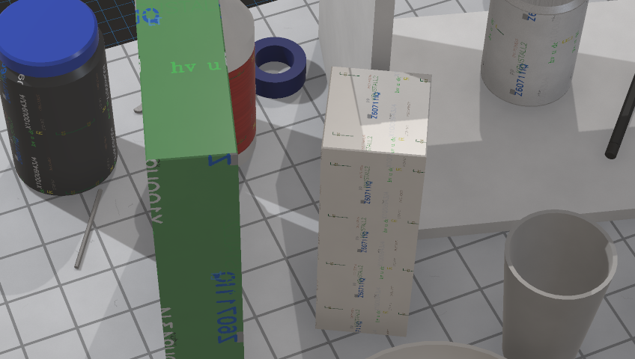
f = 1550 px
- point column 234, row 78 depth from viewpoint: 1.131 meters.
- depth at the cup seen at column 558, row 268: 1.076 meters.
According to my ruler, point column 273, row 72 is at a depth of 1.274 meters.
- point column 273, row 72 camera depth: 1.274 meters.
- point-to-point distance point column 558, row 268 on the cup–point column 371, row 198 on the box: 0.165 meters.
